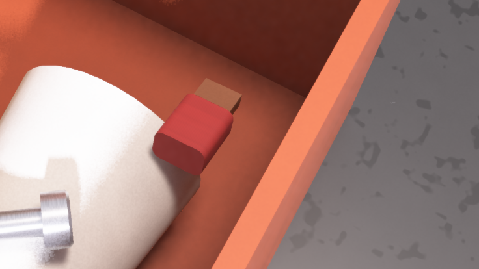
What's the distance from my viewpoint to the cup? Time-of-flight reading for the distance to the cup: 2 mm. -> It looks closer to 349 mm, so I'd double-check that 2 mm.
